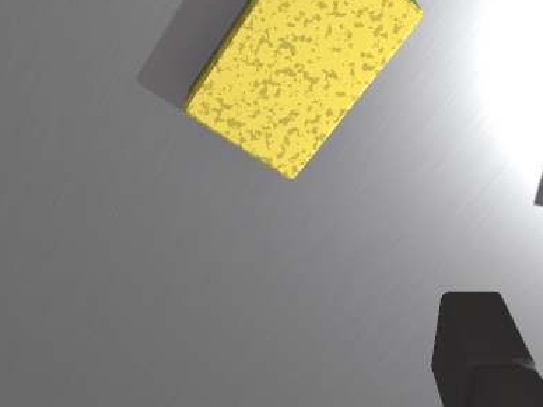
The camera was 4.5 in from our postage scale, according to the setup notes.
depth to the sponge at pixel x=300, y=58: 13.3 in
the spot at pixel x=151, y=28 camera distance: 14.1 in
